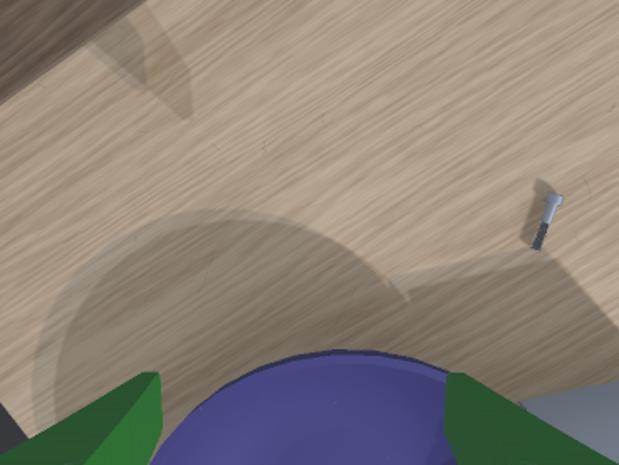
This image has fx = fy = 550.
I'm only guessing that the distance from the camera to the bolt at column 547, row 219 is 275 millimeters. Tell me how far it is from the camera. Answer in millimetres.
203 millimeters

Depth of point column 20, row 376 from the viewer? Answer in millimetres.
219 millimeters

